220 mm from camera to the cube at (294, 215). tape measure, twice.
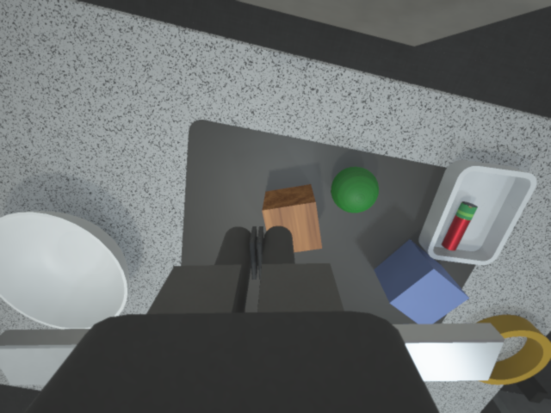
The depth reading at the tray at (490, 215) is 258 mm.
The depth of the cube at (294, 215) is 220 mm.
